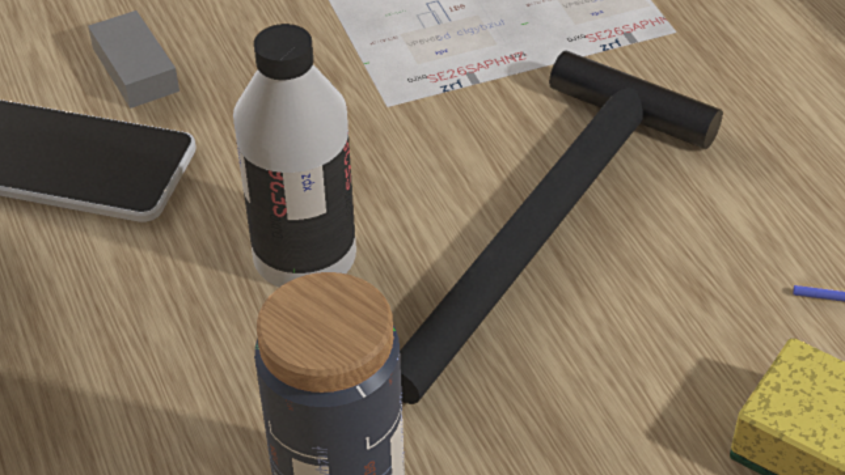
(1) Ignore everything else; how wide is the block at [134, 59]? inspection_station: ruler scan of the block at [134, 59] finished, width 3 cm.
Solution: No need to estimate: it's 3 cm.
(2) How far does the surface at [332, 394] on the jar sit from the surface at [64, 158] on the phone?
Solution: I get 28 cm.
